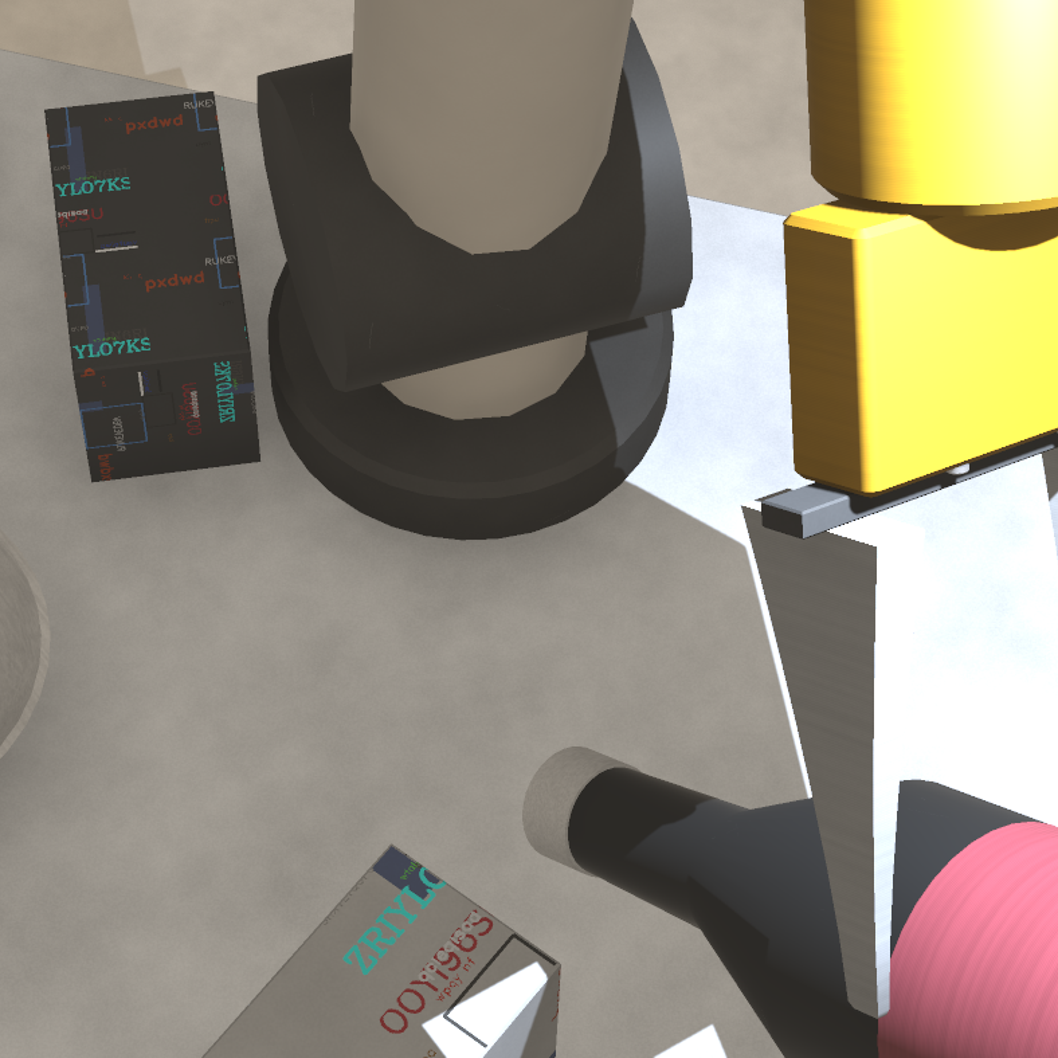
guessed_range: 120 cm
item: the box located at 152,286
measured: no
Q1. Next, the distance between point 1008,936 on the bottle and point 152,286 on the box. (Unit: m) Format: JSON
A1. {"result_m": 0.529}

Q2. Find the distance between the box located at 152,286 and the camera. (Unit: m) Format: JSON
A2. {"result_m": 1.169}

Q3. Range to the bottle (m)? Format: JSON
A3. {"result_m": 0.731}

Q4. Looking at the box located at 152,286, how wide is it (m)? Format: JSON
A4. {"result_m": 0.06}

